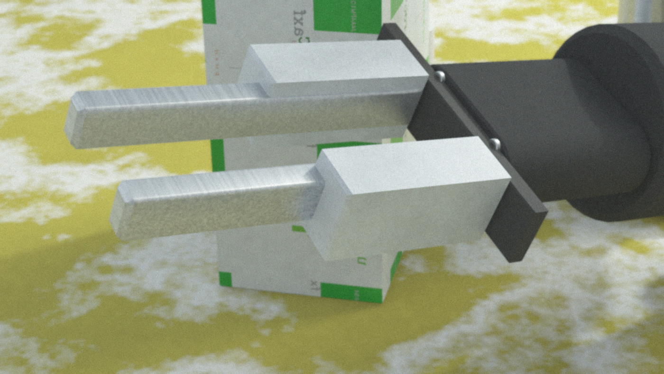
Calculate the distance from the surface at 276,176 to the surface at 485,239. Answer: The distance is about 21.6 centimetres.
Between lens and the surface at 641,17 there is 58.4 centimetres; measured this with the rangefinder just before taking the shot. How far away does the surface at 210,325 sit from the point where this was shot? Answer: Depth: 52.6 centimetres.
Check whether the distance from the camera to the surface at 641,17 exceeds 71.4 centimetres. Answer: No.
